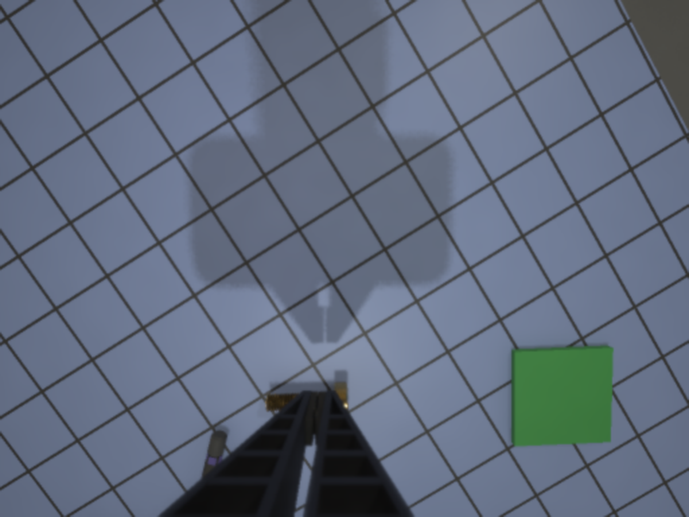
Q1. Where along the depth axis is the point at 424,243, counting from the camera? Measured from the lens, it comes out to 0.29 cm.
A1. About 16.6 cm, going by the photo. Is 0.29 cm a typo?

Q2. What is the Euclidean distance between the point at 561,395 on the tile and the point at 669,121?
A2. roughly 13.5 cm

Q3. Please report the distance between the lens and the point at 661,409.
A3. roughly 17.5 cm

